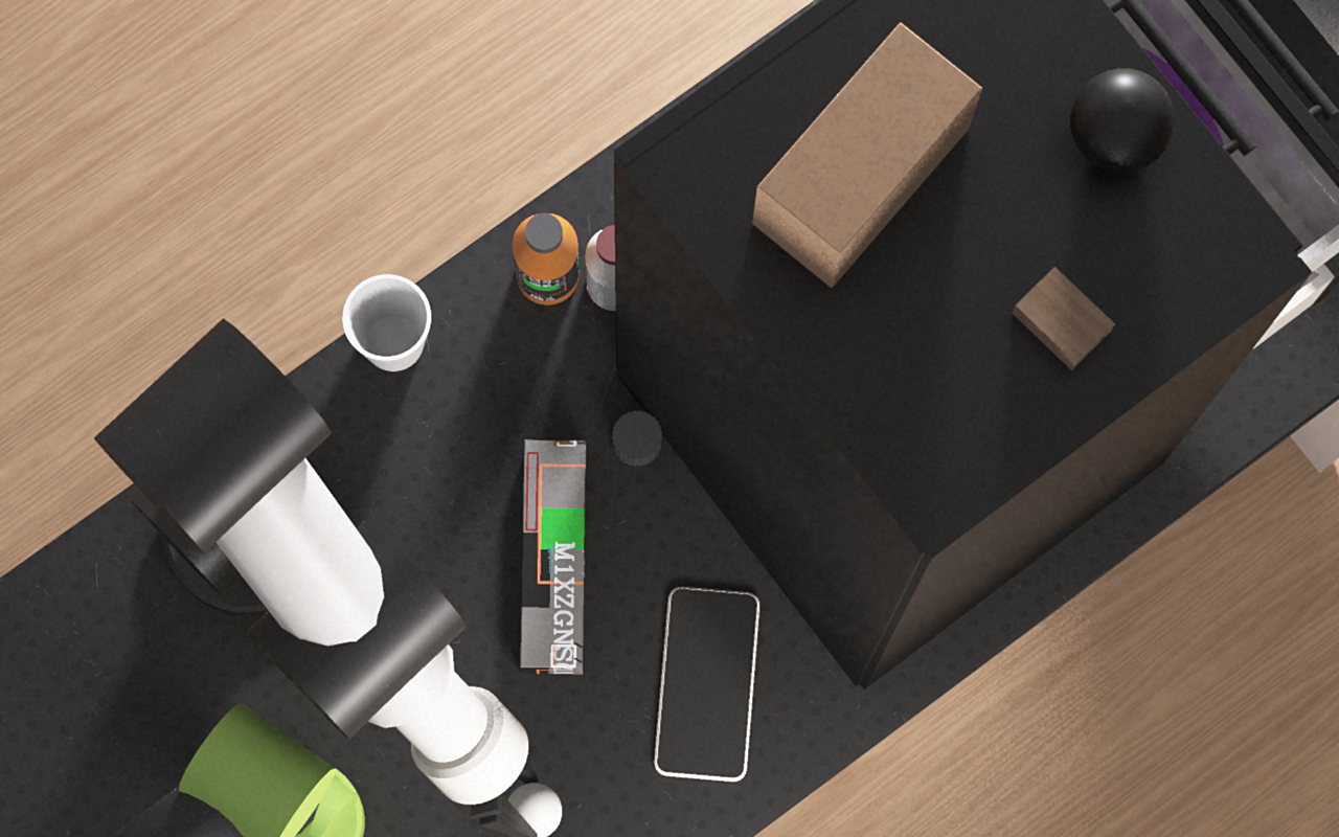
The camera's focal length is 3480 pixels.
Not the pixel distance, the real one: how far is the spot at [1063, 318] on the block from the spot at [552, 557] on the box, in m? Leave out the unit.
0.71
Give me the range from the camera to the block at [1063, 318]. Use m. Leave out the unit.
2.22
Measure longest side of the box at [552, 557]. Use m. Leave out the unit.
0.19
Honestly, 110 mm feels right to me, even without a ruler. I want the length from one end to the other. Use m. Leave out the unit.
0.19
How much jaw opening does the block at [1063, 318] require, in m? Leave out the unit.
0.05
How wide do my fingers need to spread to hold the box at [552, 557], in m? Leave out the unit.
0.05
